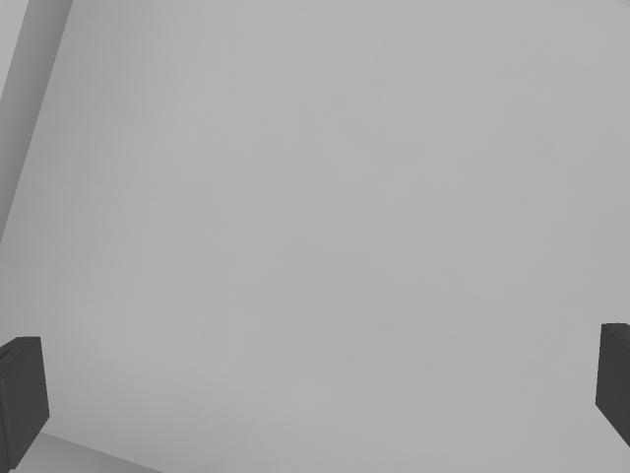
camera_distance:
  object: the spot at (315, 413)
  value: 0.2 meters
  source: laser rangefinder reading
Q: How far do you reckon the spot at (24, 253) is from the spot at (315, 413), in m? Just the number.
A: 0.084
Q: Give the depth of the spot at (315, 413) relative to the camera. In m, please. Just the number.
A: 0.2
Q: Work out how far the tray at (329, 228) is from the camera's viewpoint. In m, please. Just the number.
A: 0.188
